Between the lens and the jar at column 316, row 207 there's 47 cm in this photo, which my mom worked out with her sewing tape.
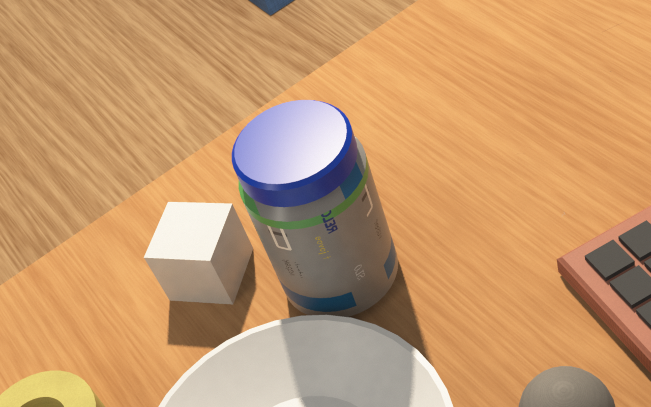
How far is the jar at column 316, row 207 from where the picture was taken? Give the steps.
Distance ~ 47.0 cm (from the question)
So the depth is 47.0 cm.
